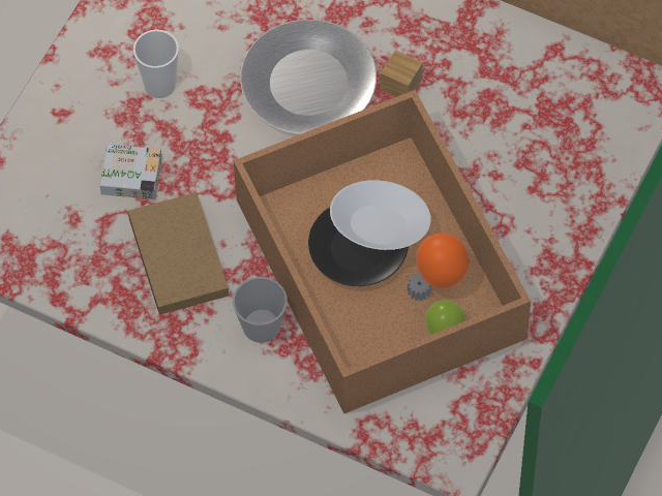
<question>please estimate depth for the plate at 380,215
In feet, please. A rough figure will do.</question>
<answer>15 ft</answer>
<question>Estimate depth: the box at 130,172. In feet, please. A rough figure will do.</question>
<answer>16 ft</answer>
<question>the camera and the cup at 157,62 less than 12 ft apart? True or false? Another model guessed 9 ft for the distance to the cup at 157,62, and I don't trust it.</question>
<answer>false</answer>
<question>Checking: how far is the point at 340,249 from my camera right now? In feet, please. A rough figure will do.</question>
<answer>15 ft</answer>
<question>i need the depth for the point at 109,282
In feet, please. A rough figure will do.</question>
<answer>15 ft</answer>
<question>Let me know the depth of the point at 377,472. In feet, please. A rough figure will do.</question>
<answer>18 ft</answer>
